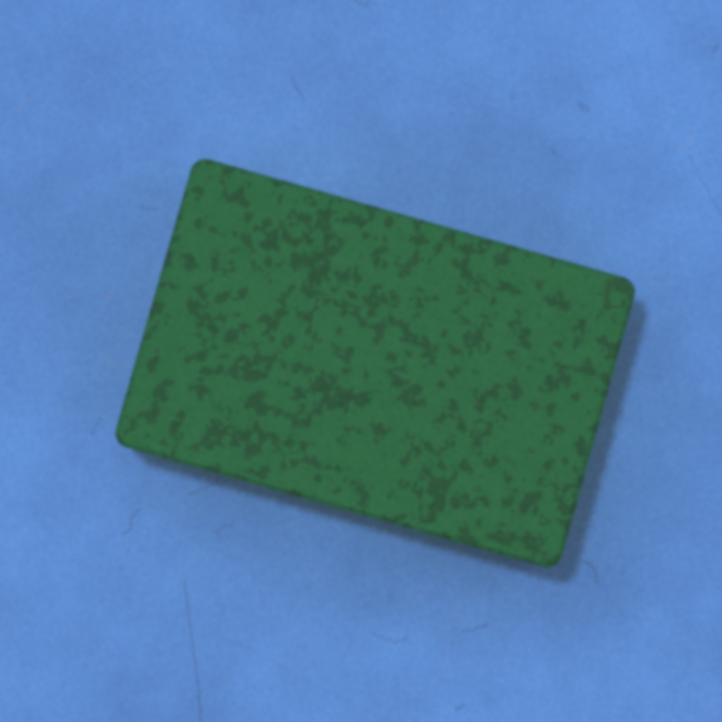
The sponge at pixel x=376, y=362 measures 0.066 metres across.
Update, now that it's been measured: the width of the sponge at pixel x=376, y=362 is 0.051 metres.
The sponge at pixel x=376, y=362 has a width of 0.051 metres.
